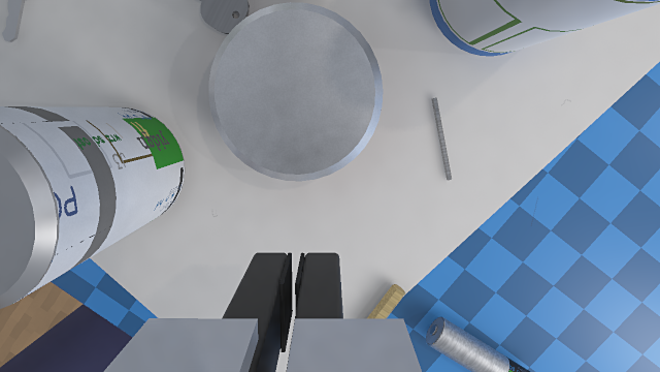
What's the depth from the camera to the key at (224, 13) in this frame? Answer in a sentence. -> I'd estimate 23 cm.
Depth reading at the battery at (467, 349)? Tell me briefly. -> Around 25 cm.
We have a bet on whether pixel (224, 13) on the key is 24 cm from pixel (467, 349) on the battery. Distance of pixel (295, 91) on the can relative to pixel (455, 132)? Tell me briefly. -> About 10 cm.
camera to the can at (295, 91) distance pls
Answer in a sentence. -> The camera is 21 cm from the can at (295, 91).
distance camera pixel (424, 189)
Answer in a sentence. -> It's about 25 cm away.
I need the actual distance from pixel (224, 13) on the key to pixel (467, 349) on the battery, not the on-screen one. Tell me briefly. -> About 23 cm, straight-line.
